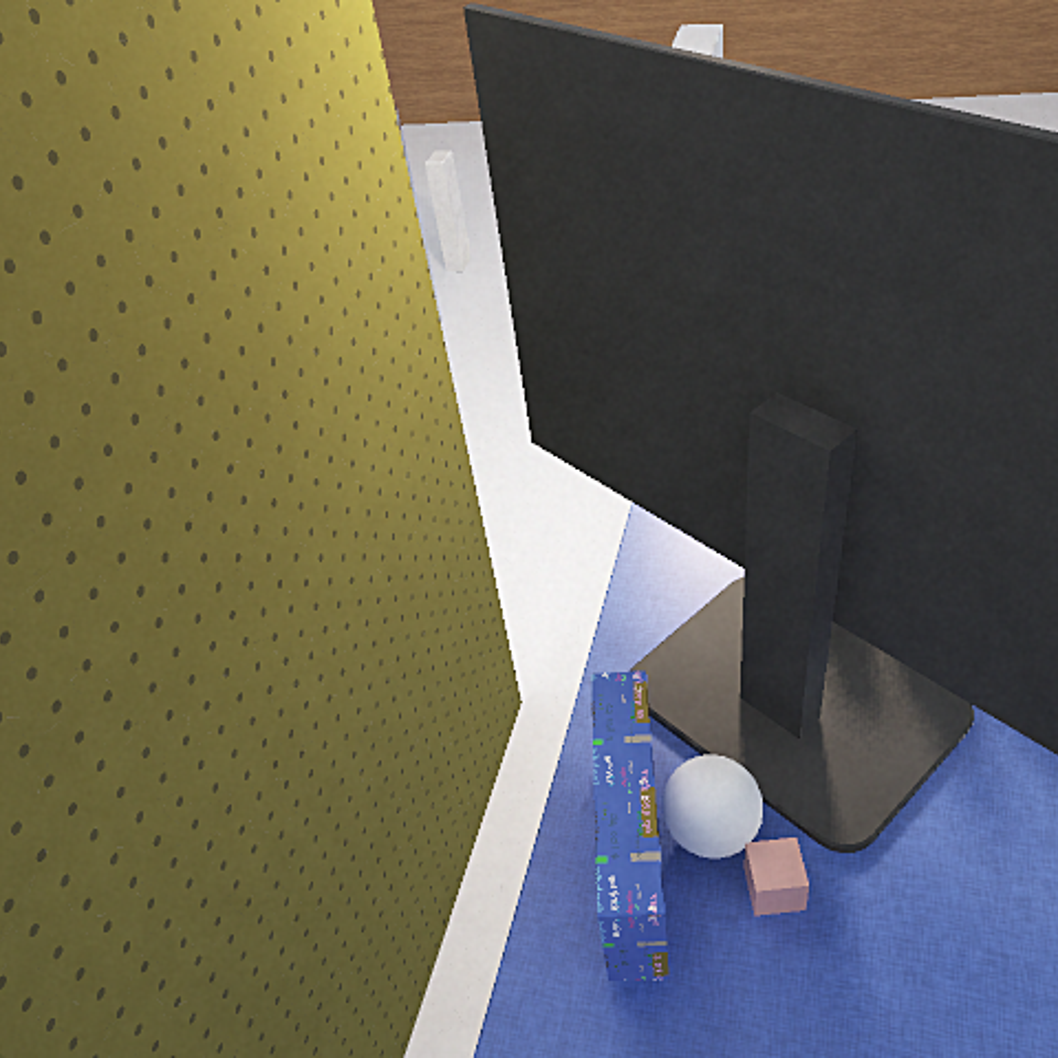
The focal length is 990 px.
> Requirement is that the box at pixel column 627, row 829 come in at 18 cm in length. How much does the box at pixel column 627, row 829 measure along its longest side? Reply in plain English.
Along its longest axis, the box at pixel column 627, row 829 measures 19.2 cm.
